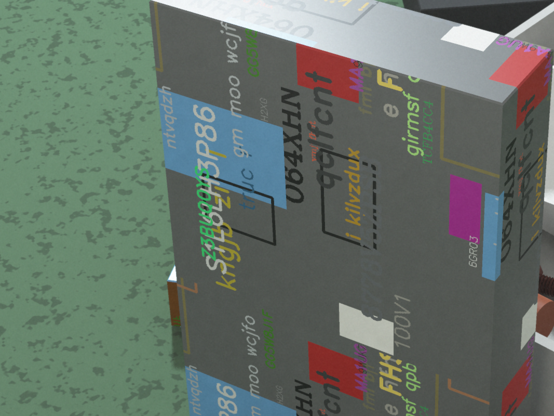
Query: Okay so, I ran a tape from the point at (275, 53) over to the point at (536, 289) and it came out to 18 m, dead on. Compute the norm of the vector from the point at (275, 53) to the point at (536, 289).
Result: That 18 m doesn't fit this picture. I'd estimate 18 centimeters.
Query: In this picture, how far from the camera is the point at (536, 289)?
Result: 85 centimeters, roughly.
